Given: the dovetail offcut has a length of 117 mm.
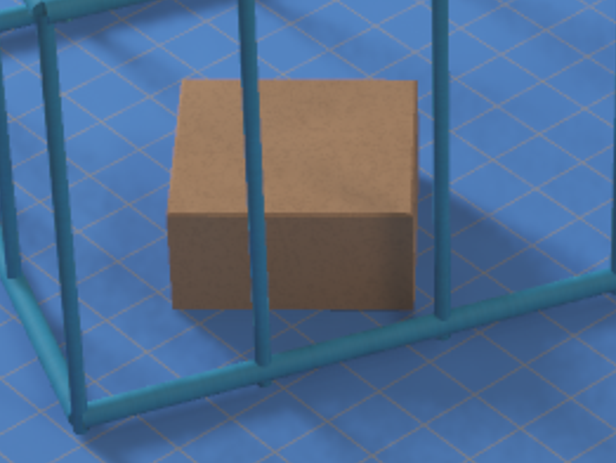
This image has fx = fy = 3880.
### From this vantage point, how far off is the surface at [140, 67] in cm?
111.8 centimetres

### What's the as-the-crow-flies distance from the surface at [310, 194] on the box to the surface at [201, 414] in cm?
6.5 centimetres

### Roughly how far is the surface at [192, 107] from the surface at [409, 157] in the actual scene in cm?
6.3 centimetres

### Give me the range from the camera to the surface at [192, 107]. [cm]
104.7 centimetres

